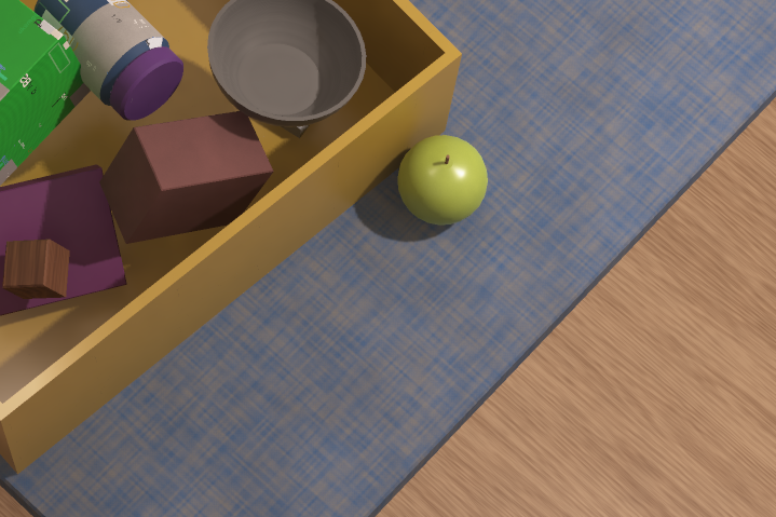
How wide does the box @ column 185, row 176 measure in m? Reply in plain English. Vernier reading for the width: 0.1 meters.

0.1 meters

